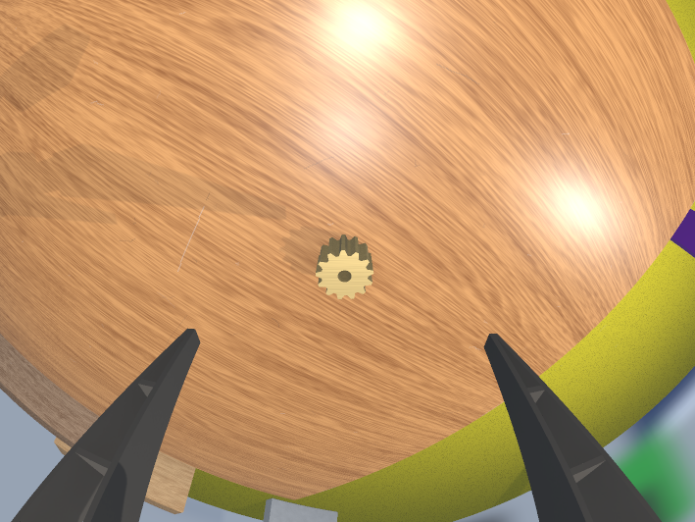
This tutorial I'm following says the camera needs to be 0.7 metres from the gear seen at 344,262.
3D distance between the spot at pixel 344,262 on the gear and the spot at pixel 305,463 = 0.31 metres
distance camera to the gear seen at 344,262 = 0.15 metres
